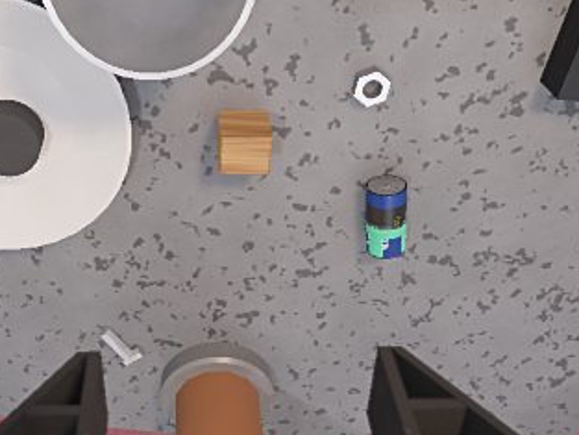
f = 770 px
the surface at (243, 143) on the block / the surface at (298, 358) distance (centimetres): 21.8
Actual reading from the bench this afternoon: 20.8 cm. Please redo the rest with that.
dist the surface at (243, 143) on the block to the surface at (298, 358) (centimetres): 20.8
